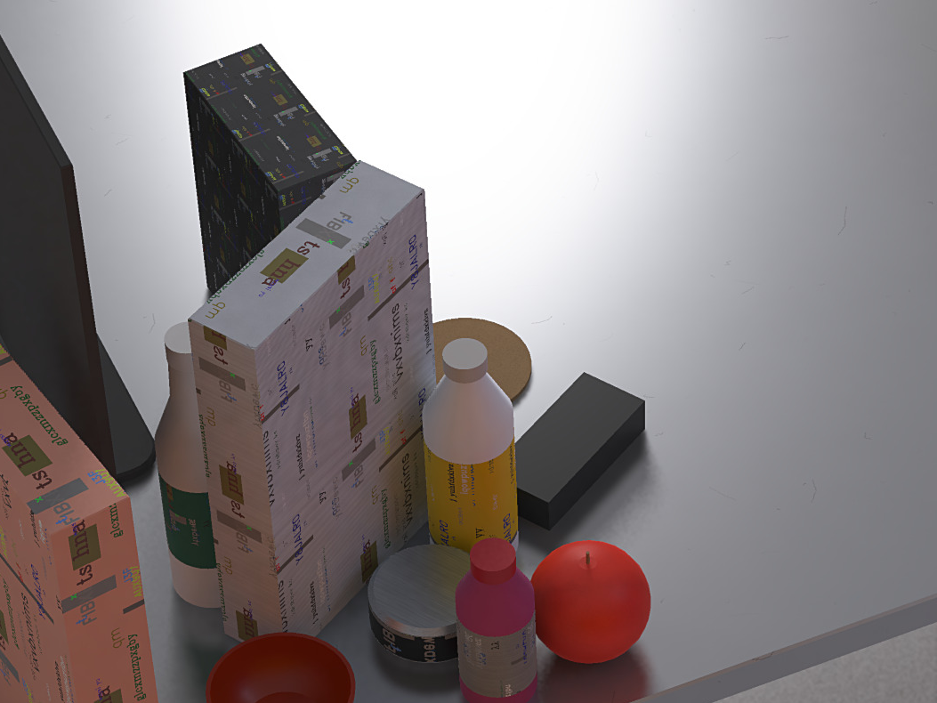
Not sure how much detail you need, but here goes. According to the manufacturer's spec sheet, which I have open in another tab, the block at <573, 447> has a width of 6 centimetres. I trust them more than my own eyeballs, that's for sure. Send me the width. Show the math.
Physical size = 6.0 cm (your figure)
Answer: 6.0 cm
